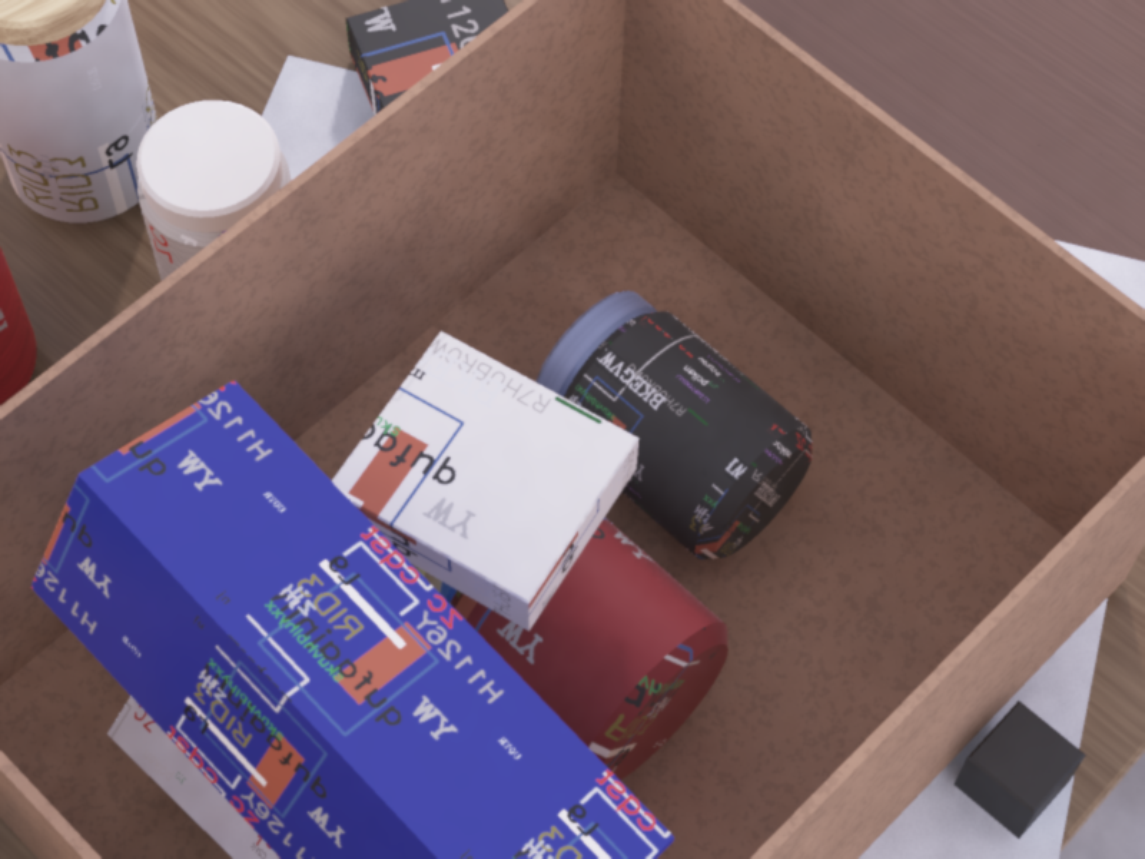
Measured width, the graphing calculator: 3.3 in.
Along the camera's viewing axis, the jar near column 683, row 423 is 34.7 in out.
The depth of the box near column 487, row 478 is 31.2 in.
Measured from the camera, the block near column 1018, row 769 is 33.6 in away.
